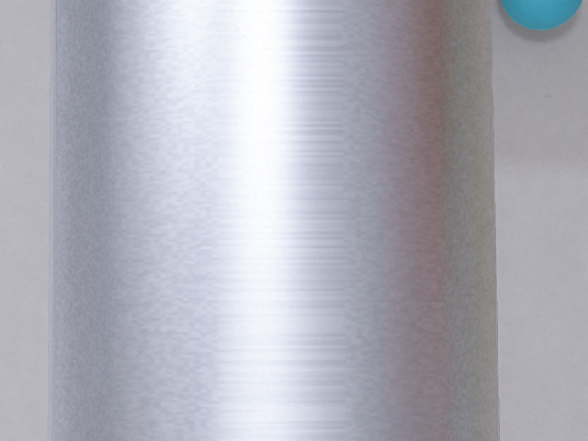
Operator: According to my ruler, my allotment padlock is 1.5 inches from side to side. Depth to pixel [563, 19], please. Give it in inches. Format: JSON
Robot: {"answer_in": 23.9}
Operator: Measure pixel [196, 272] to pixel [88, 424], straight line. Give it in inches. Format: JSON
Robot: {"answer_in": 1.2}
